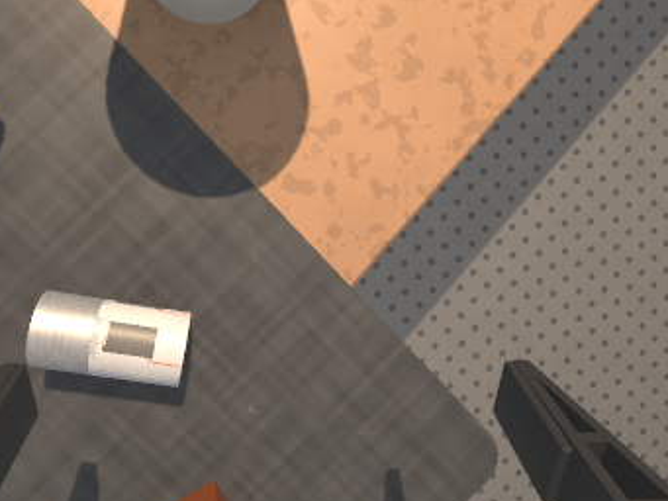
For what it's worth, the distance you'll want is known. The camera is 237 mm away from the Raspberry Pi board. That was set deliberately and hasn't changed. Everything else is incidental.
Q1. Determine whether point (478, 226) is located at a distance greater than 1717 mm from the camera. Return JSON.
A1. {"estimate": false}

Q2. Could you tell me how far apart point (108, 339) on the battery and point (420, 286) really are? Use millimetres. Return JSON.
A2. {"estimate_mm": 935}

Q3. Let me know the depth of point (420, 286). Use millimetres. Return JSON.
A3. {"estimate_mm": 1061}

